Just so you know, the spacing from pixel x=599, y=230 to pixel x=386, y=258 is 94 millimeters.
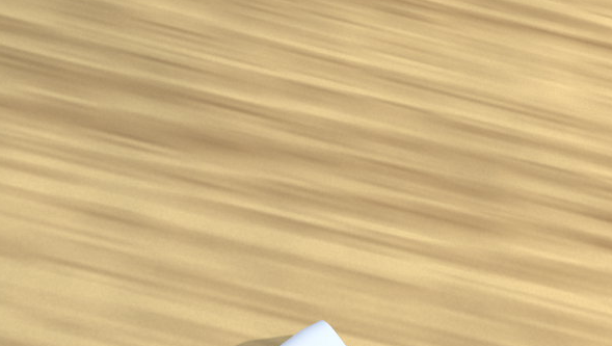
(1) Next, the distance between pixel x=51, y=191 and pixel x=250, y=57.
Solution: 103 millimeters
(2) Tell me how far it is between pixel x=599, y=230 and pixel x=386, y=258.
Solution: 94 millimeters
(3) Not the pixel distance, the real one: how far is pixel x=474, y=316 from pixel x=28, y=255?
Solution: 166 millimeters
